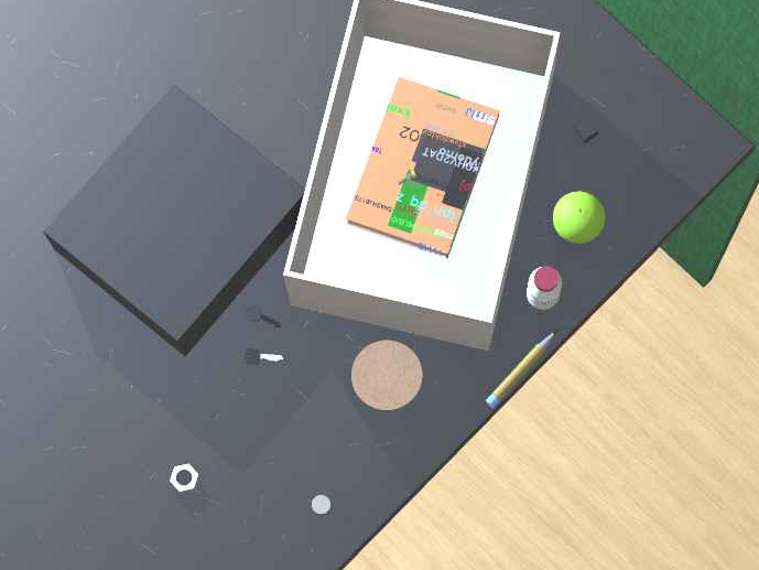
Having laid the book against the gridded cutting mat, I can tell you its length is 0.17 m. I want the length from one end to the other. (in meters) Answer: 0.17 m
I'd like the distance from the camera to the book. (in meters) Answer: 2.6 m
